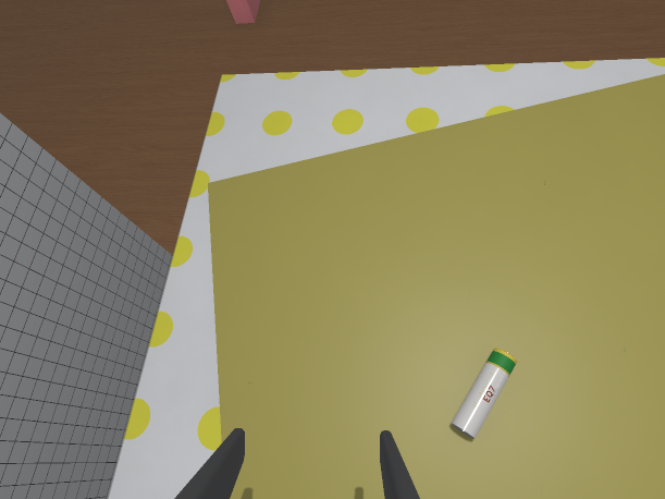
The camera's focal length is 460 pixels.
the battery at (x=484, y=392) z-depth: 25.5 cm
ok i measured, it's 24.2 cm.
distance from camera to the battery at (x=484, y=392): 24.2 cm
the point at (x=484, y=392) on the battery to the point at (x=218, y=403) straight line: 15.4 cm
